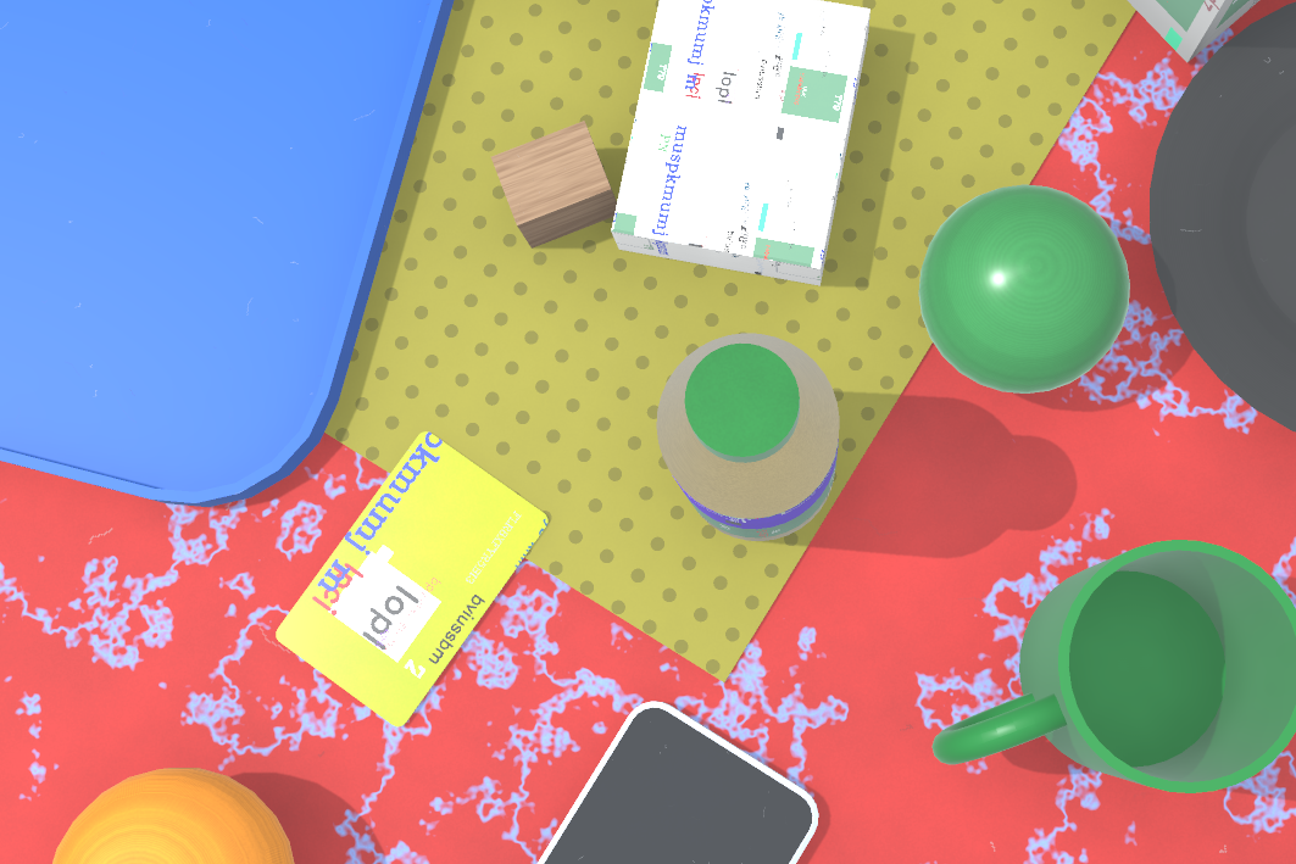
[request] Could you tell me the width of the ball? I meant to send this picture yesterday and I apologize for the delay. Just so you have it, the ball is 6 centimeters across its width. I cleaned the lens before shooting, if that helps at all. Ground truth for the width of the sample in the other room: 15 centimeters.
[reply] 6 centimeters.
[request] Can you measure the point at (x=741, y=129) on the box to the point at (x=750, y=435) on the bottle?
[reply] About 15.1 centimeters.
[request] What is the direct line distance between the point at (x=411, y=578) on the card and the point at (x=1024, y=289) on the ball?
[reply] About 20.9 centimeters.
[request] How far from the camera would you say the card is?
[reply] About 57.1 centimeters.
